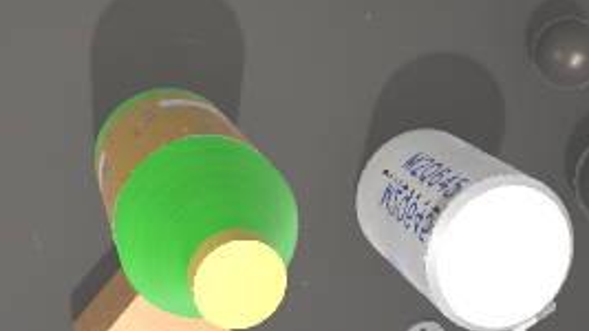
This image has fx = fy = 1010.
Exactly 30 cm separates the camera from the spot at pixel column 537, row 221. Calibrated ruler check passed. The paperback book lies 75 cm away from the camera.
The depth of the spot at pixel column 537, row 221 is 30 cm.
